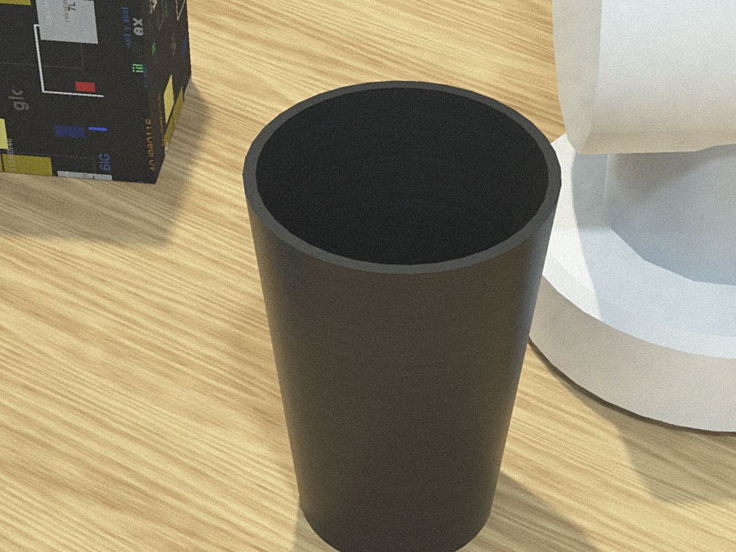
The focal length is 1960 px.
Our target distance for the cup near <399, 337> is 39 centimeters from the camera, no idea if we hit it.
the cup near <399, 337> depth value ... 44 centimeters.
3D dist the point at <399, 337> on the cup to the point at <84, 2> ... 19.5 centimeters.
